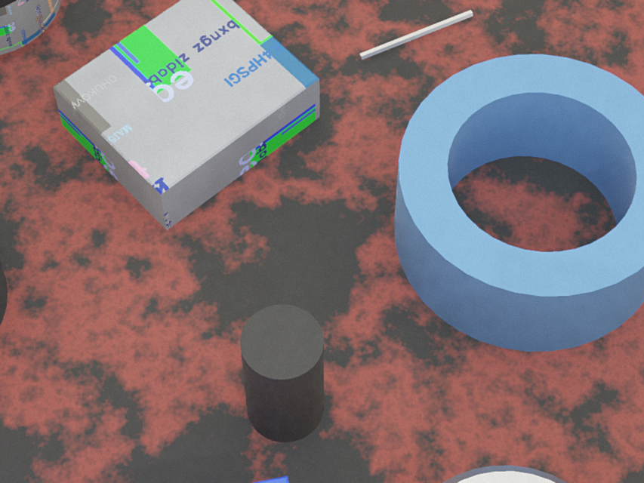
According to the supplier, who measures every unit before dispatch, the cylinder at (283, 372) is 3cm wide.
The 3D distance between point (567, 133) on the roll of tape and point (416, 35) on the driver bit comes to 9cm.
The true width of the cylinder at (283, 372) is 3cm.
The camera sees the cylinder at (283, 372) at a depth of 58cm.
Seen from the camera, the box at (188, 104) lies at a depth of 68cm.
